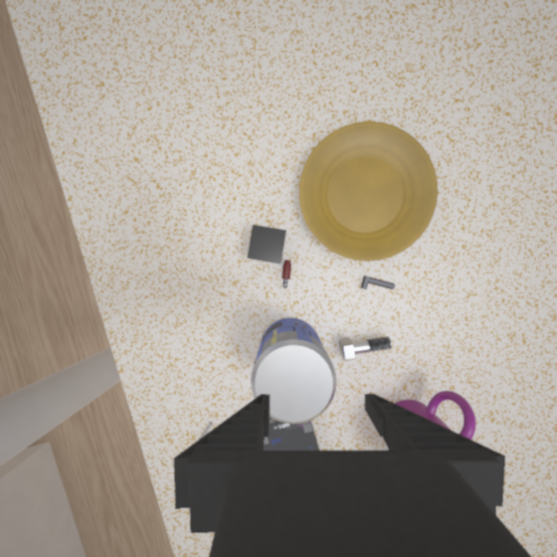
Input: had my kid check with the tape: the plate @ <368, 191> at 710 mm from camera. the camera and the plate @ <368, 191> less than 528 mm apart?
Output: no
